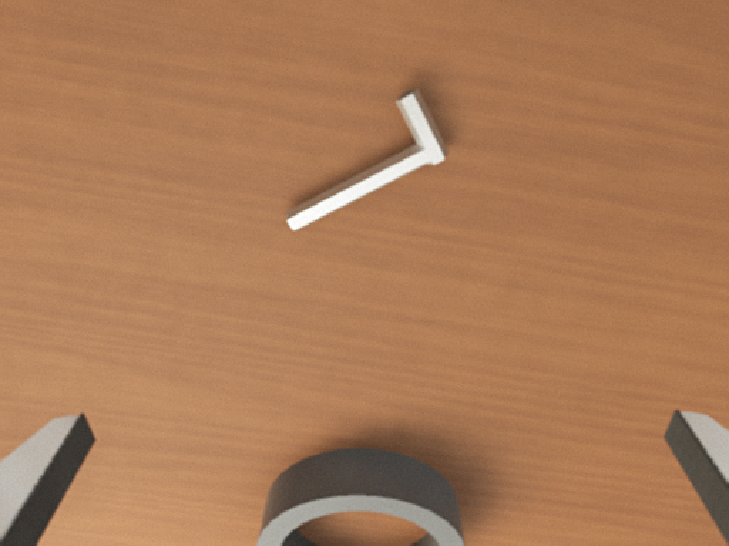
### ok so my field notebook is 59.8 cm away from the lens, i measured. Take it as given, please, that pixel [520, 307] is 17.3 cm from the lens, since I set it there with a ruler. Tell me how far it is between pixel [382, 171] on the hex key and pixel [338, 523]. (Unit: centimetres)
17.7 cm

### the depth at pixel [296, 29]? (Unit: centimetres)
12.9 cm from the camera.

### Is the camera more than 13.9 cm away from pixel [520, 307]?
yes

